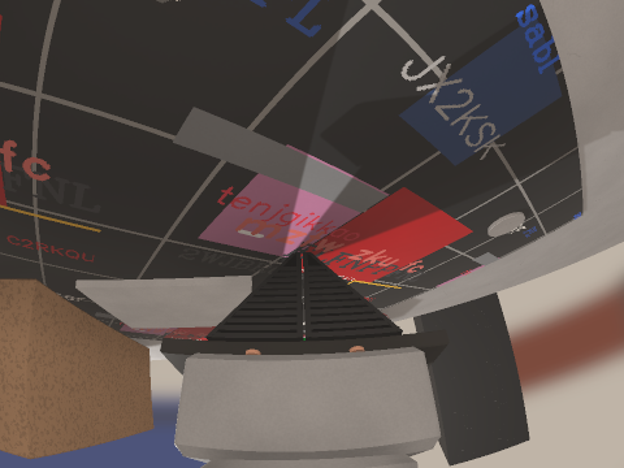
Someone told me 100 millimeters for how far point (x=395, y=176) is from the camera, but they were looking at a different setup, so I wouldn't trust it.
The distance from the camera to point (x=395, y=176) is 97 millimeters.
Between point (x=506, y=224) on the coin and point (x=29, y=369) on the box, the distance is 256 millimeters.
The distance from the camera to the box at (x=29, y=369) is 101 millimeters.
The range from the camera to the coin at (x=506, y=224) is 143 millimeters.
